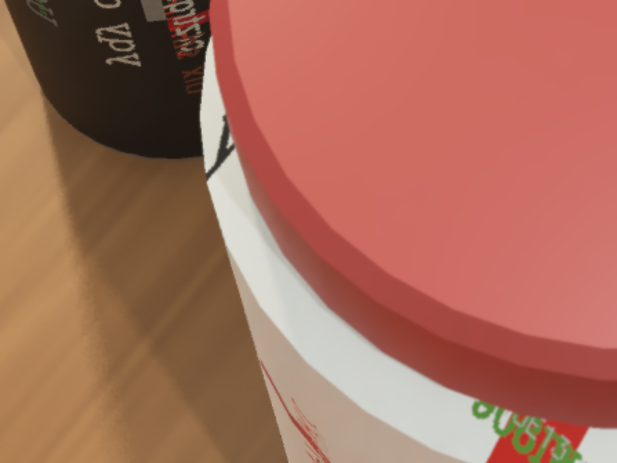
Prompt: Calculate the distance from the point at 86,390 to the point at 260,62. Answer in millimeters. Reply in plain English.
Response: It's about 153 mm.

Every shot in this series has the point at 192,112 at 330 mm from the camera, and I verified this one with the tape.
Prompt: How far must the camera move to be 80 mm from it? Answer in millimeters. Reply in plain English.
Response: That would be 250 mm.

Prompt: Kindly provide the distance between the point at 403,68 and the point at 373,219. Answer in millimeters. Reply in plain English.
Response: 16 mm

